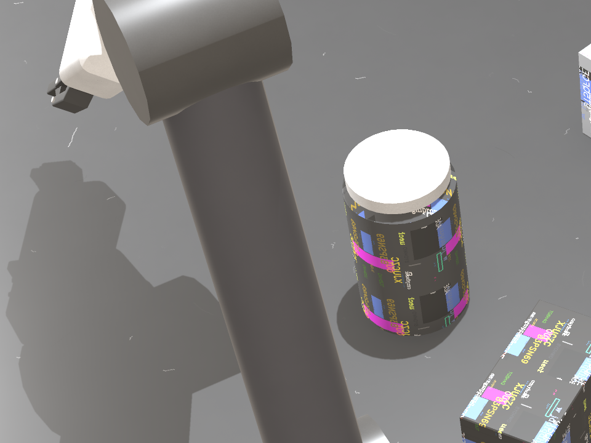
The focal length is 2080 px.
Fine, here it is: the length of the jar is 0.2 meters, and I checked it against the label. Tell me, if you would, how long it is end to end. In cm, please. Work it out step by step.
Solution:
True size = 20.0 cm (your figure)
So the length is 20.0 cm.
